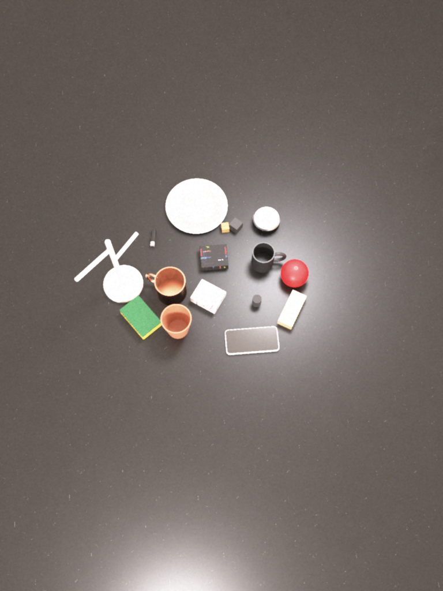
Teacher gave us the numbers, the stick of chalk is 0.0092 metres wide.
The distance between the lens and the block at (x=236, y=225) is 2 metres.
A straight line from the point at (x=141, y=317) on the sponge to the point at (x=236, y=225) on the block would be 0.4 metres long.
